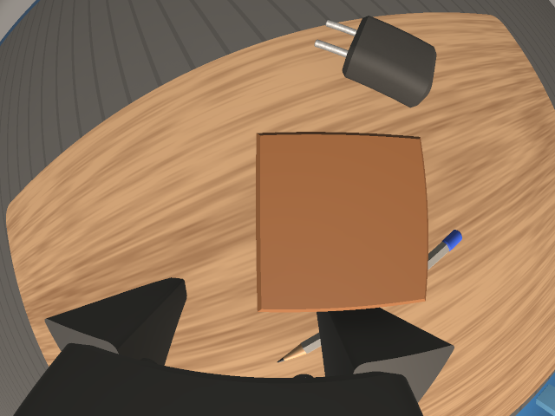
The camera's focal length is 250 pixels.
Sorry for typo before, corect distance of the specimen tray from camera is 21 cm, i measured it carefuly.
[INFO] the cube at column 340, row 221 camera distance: 6.6 cm.
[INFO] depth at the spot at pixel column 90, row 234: 12.3 cm.
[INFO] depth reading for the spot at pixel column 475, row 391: 10.1 cm.
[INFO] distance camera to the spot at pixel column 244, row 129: 12.2 cm.
